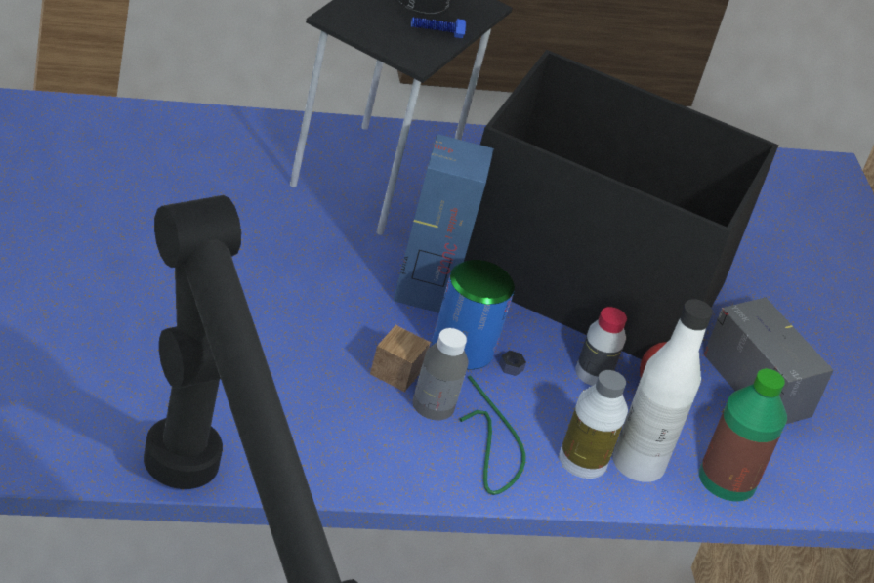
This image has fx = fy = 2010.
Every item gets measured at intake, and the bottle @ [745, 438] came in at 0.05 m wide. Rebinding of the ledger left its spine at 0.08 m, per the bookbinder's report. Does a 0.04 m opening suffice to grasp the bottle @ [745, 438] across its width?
No
